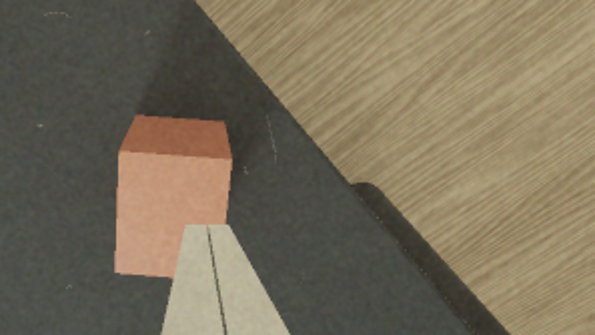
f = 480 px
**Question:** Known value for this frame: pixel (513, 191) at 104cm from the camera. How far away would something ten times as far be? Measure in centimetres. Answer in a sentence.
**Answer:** Going by the figure you gave, it's 1040 cm.

